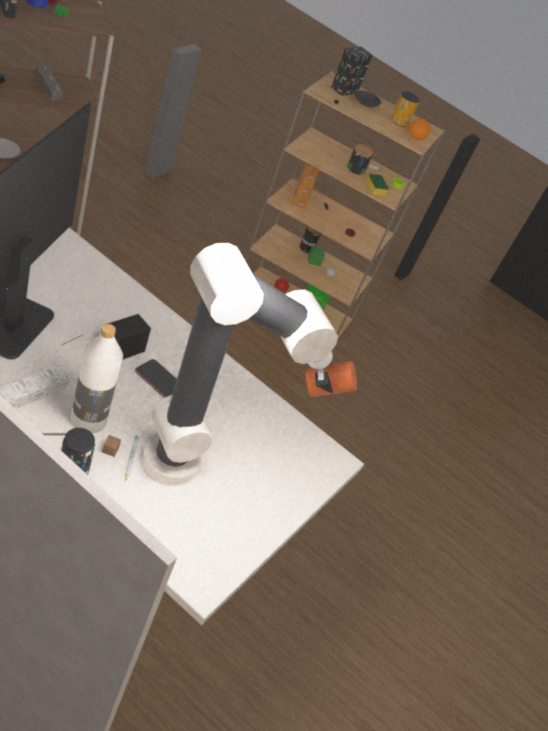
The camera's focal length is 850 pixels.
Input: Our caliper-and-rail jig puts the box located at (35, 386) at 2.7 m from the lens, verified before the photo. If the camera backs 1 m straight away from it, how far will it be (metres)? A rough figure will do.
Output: That comes to 3.7 m.
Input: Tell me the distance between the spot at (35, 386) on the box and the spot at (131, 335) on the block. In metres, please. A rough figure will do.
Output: I get 0.4 m.
